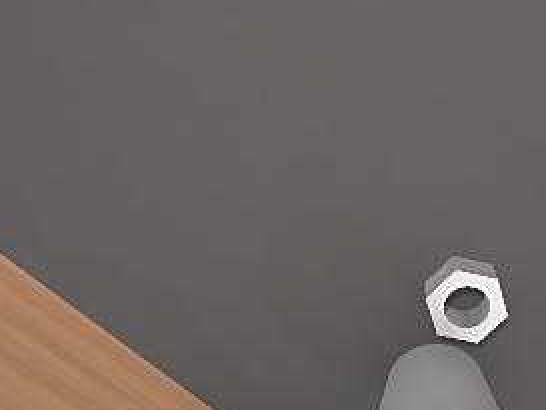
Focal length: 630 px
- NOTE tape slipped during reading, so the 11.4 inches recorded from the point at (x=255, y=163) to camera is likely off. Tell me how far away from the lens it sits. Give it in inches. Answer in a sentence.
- The depth is 11 inches.
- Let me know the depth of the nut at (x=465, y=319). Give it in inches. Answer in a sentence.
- It's about 10.7 inches away.
